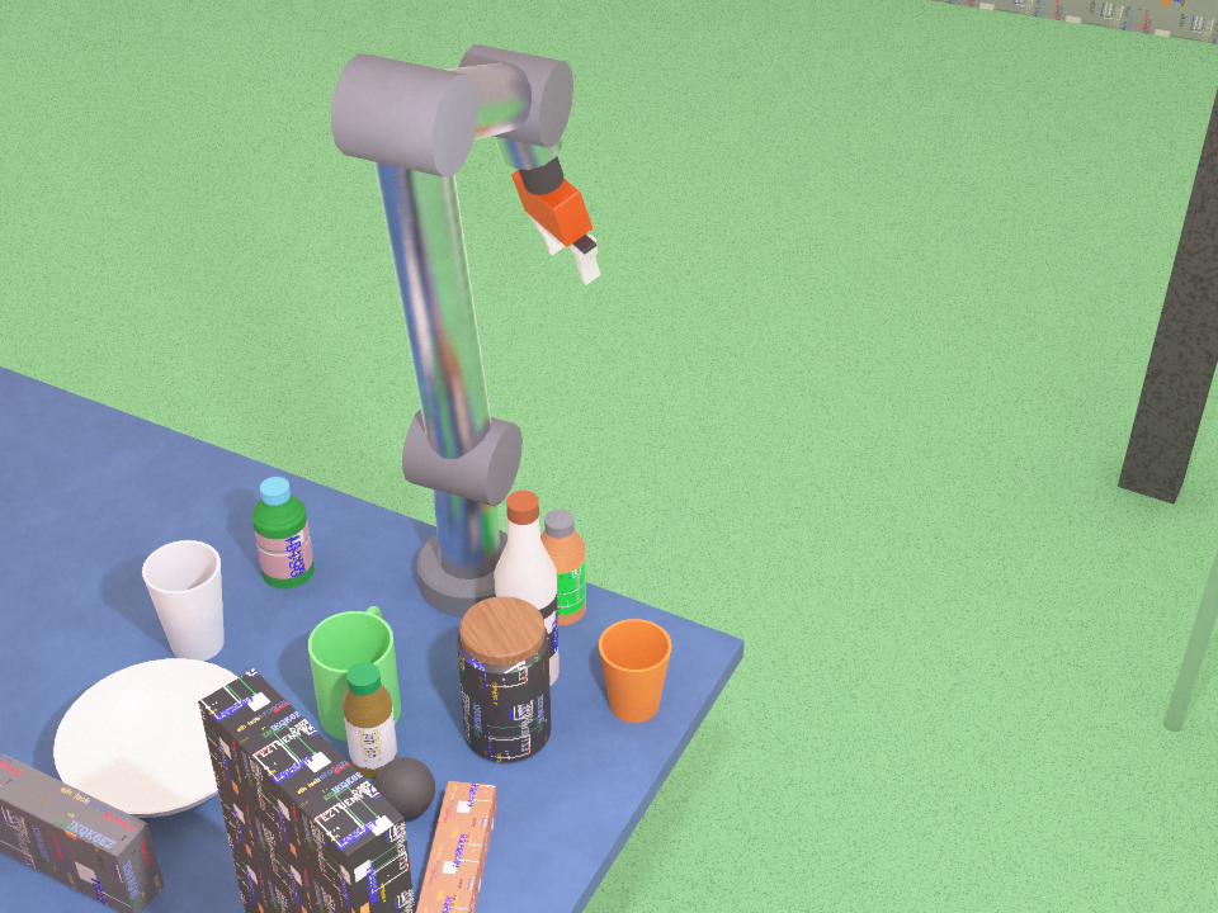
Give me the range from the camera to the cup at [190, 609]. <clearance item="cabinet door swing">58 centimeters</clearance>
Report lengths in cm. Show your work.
Actual size ~ 6.5 cm
Endpoints: (154, 602), (221, 598)
Size in pixels = sqrt((221 - 154)**2 + (602 - 598)**2) = 67 px
Focal length ~ 1760 px
Depth = focal length * actual size / size in pixels = 1760 * 6.5 / 67 = 170.7 cm
